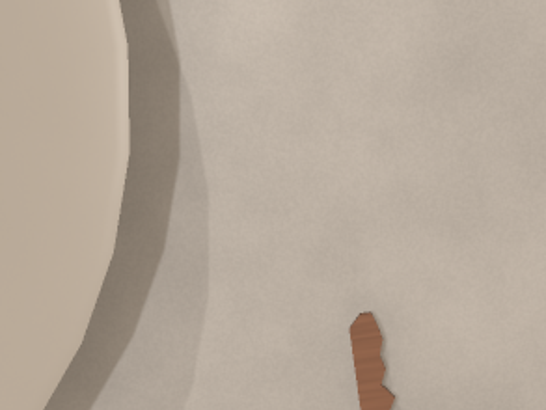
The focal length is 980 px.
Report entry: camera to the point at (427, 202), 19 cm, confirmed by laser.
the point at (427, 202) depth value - 19 cm
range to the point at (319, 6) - 18.8 cm
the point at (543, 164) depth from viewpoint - 18.8 cm
